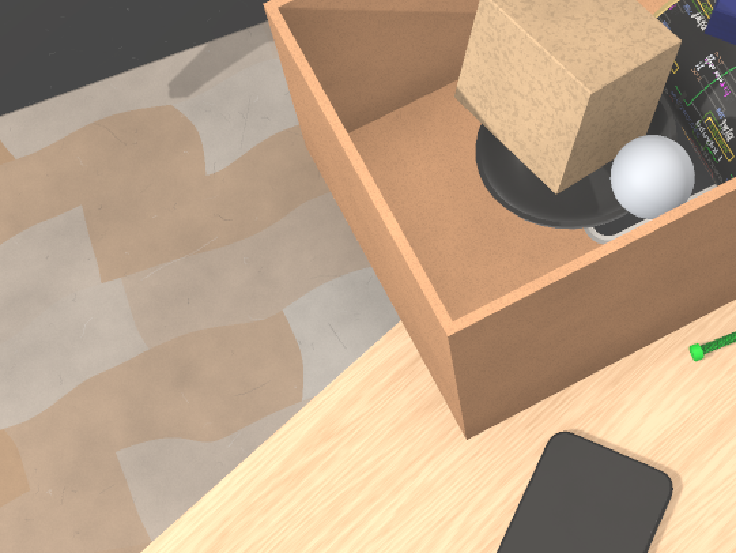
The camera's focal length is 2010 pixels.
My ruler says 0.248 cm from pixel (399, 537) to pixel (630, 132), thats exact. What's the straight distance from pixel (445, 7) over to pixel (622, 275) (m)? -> Straight line: 0.199m.
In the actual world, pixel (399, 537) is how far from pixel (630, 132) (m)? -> About 0.248m, going by the photo. Is 0.248 cm a typo?
